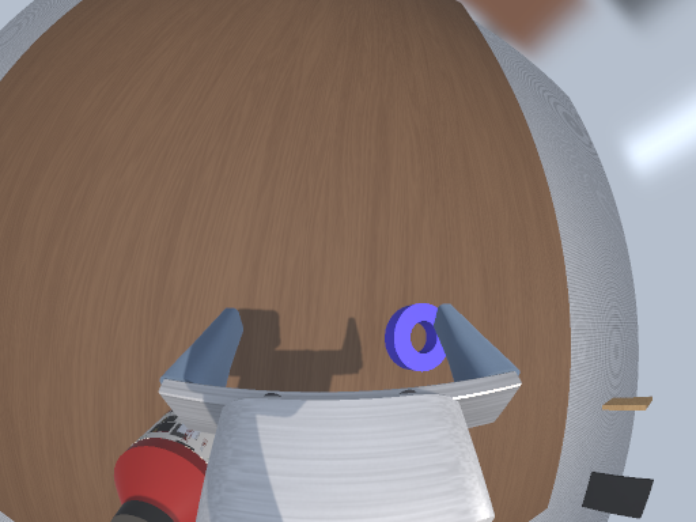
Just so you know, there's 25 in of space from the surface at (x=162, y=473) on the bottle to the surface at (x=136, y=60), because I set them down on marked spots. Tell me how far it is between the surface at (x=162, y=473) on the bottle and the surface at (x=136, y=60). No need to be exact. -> 25 in
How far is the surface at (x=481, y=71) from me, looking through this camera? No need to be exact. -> 28 in
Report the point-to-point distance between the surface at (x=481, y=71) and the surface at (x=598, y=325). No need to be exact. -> 131 in
